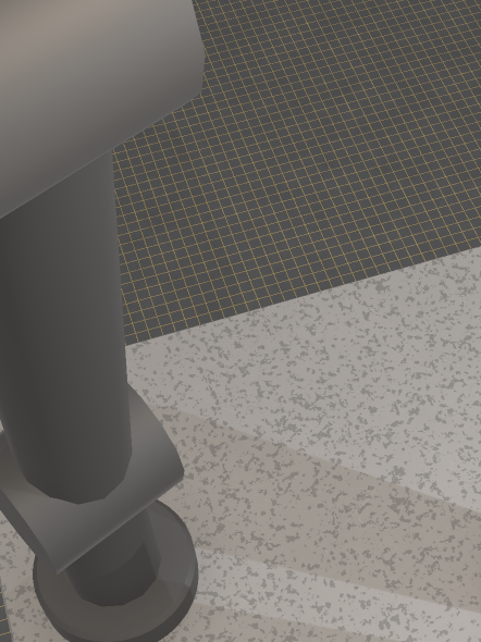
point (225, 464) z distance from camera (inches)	38
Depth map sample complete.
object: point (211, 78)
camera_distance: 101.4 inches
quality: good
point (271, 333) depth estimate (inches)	42.6
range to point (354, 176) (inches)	94.2
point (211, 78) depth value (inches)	101.4
